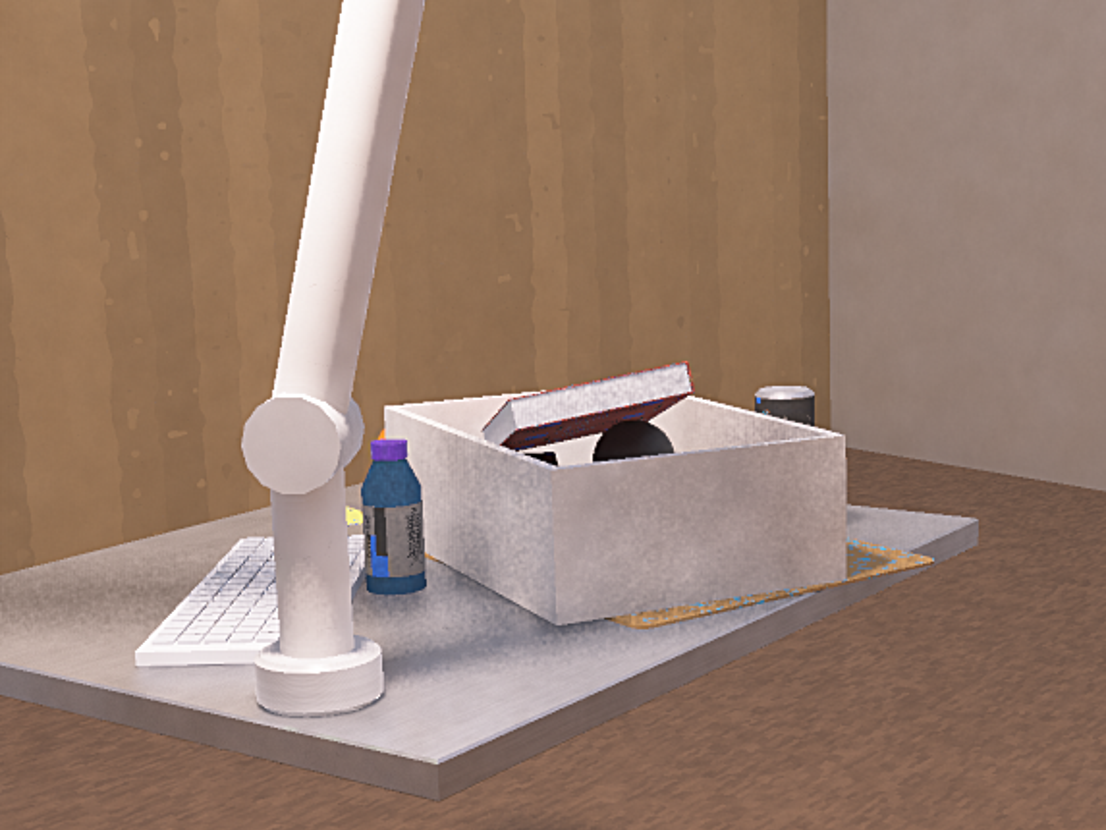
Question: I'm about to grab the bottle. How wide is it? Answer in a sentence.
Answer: The width across the bottle works out to 5 cm.

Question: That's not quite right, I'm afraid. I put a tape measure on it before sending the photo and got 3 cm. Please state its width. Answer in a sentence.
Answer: The true width of the bottle is 3 cm.

